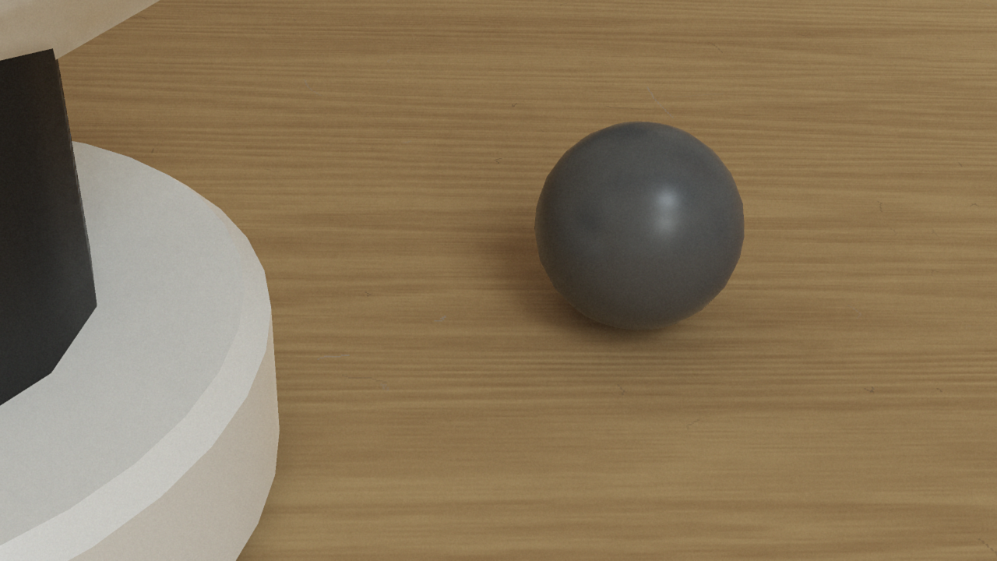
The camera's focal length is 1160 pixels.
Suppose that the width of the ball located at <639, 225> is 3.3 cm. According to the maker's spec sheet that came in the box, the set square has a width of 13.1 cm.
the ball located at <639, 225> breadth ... 3.3 cm.
